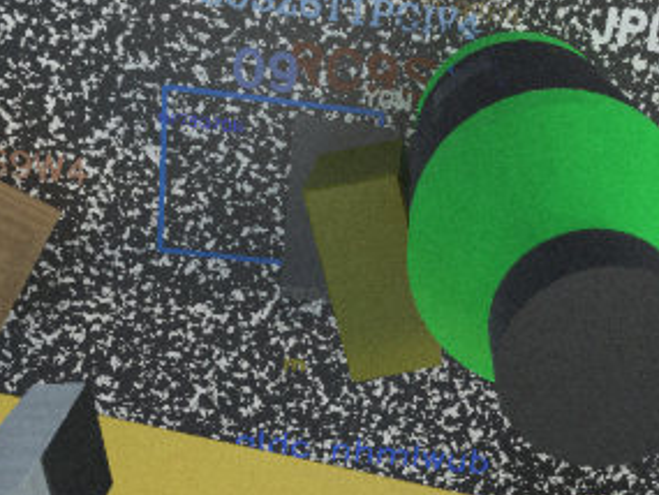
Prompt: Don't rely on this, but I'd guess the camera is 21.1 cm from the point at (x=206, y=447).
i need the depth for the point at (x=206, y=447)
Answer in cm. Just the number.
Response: 26.6

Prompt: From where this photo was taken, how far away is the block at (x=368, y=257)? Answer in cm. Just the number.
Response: 20.2

